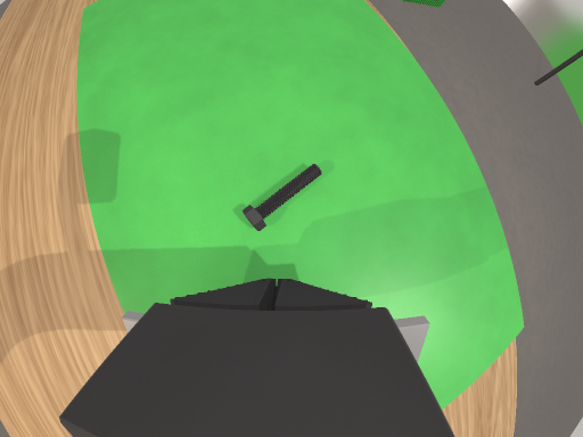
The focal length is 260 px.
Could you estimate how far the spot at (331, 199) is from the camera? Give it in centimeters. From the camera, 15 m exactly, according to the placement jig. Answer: That 15 m doesn't fit this picture. I'd estimate 14.8 cm.
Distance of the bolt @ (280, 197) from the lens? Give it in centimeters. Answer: about 13.4 cm
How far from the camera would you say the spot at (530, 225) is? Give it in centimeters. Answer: about 119.9 cm
